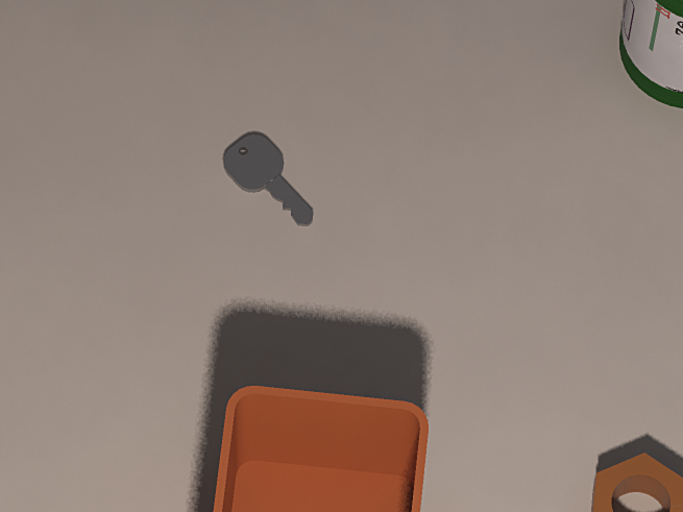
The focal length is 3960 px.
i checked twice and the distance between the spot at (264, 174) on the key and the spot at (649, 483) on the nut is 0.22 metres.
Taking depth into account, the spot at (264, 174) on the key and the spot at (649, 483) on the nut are 0.22 metres apart.
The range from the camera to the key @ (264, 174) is 1.74 metres.
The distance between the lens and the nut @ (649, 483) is 1.67 metres.
